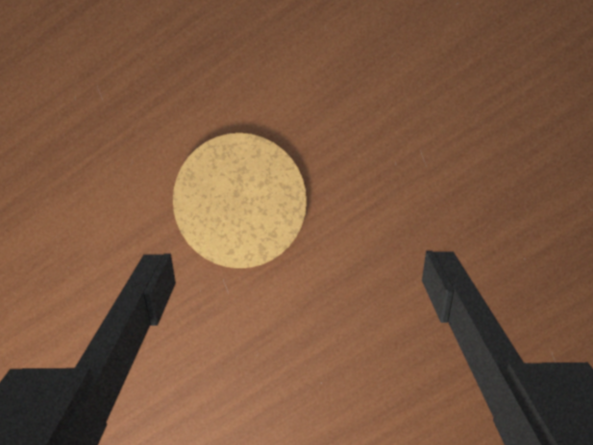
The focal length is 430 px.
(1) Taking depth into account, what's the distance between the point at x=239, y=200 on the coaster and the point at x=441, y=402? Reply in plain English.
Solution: As the crow flies, the point at x=239, y=200 on the coaster to the point at x=441, y=402 is 18.9 cm.
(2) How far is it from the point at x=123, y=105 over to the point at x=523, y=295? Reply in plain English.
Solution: The distance from the point at x=123, y=105 to the point at x=523, y=295 is 29.3 cm.
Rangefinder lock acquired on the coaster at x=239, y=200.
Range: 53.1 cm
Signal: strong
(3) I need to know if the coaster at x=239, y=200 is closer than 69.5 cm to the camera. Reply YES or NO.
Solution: YES
